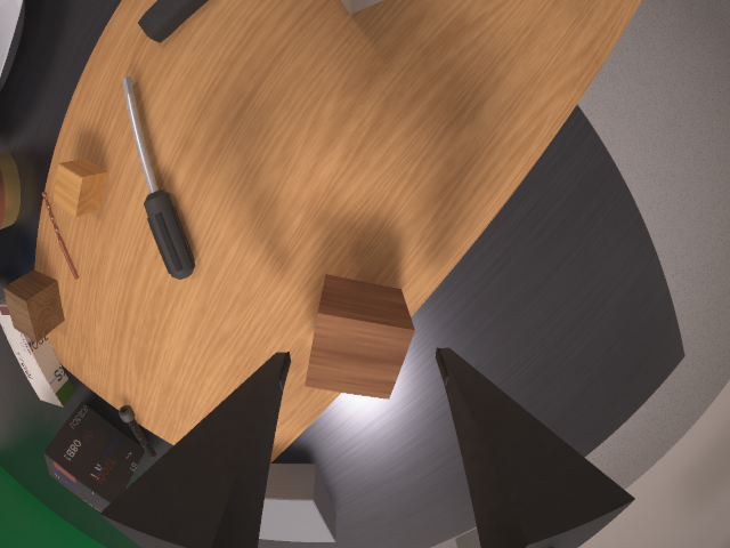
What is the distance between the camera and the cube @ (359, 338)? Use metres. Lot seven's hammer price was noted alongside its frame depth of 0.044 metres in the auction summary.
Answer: roughly 0.117 metres
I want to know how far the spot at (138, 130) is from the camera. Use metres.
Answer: roughly 0.106 metres
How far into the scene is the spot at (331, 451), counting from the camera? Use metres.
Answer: roughly 0.197 metres
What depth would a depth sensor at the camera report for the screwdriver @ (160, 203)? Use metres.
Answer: roughly 0.117 metres
